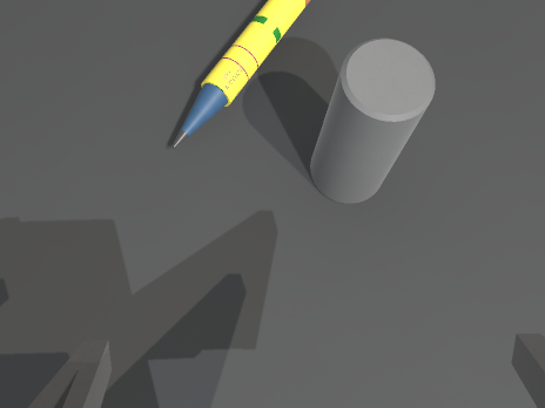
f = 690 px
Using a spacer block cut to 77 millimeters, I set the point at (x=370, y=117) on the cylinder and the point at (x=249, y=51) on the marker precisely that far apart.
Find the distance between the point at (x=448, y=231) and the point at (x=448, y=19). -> roughly 90 millimeters
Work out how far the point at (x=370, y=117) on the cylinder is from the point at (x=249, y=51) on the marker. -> 77 millimeters
